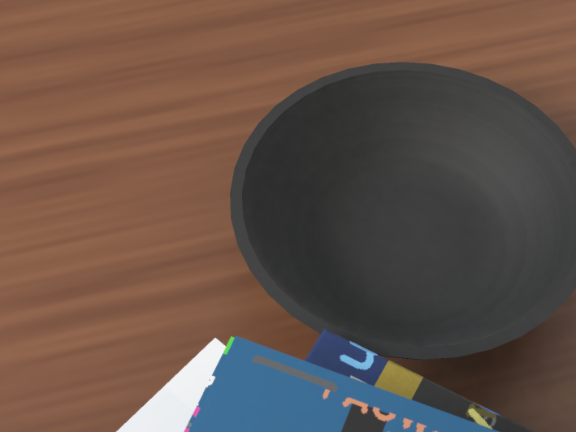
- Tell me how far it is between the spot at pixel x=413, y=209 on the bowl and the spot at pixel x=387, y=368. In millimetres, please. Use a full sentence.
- The Euclidean distance from the spot at pixel x=413, y=209 on the bowl to the spot at pixel x=387, y=368 measures 65 millimetres.
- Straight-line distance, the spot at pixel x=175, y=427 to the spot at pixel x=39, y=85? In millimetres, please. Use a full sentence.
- Between the spot at pixel x=175, y=427 and the spot at pixel x=39, y=85, the distance is 148 millimetres.
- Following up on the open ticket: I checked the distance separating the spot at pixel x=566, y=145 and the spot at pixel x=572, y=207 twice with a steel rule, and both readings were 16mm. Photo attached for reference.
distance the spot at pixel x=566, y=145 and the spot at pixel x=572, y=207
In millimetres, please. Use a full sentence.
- The spot at pixel x=566, y=145 and the spot at pixel x=572, y=207 are 16 millimetres apart.
